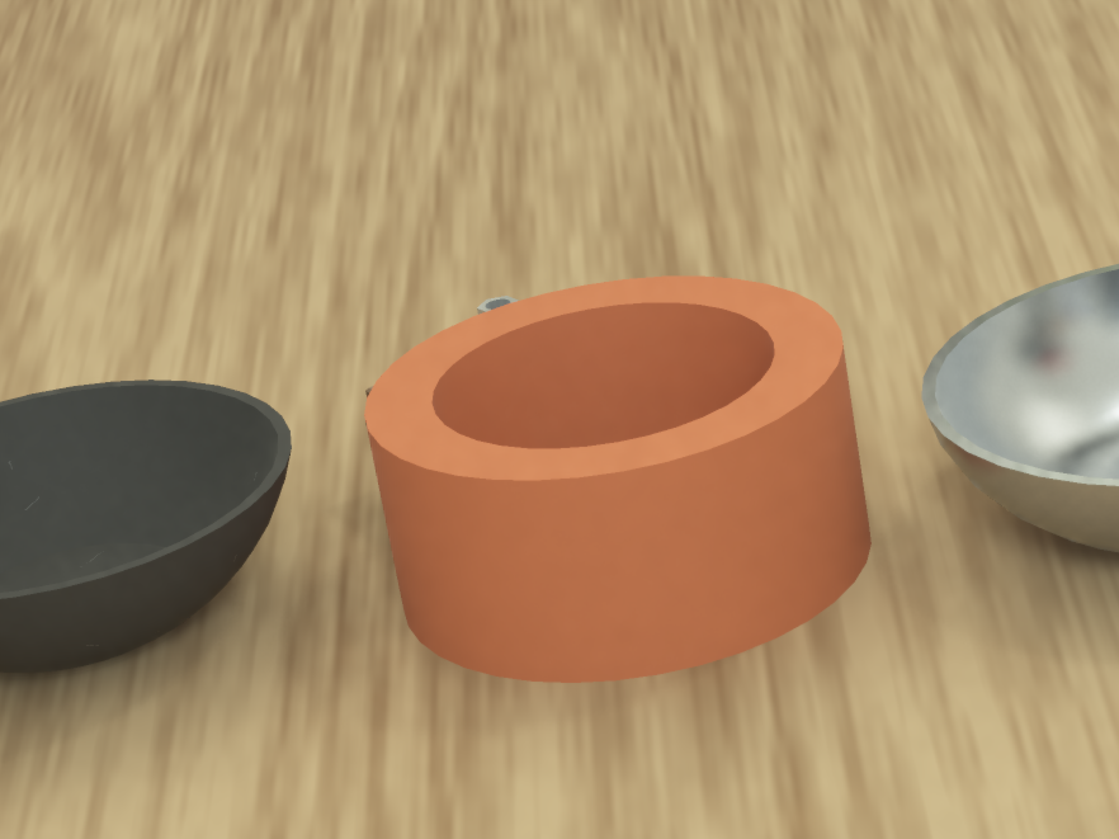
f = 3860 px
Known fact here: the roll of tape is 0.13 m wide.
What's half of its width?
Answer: 0.065 m
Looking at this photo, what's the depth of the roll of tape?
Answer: 1.006 m
